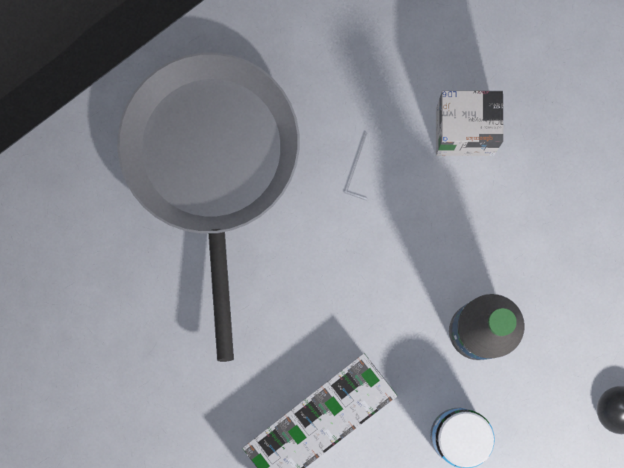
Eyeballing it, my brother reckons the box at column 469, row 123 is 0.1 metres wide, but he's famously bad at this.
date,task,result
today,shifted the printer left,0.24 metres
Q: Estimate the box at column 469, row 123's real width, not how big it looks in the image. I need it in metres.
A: ~0.08 metres
